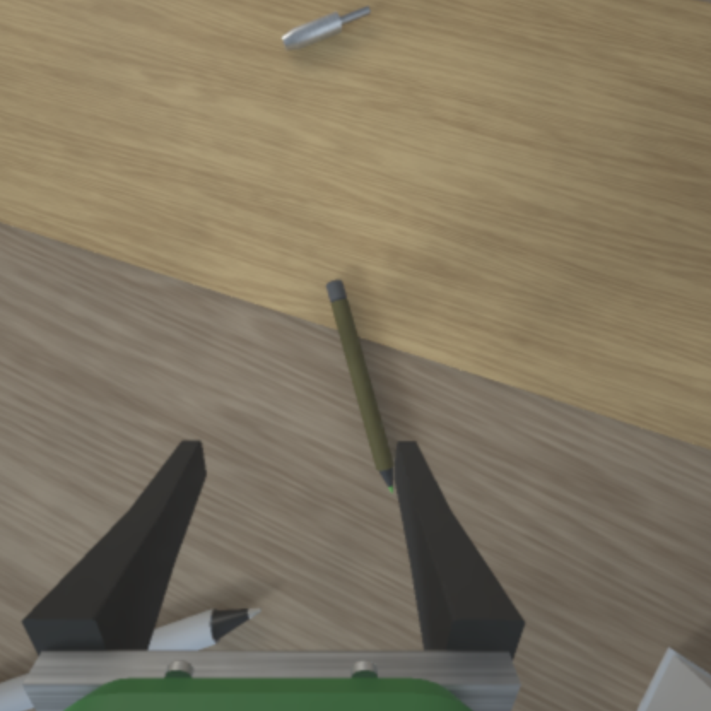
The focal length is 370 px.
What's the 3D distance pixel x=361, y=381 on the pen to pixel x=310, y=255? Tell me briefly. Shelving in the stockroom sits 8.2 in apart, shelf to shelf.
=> Close to 2.7 in.
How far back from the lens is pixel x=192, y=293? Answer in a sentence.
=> That's 7.2 in.
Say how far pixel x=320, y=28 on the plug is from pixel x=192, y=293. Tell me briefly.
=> Roughly 6.1 in.
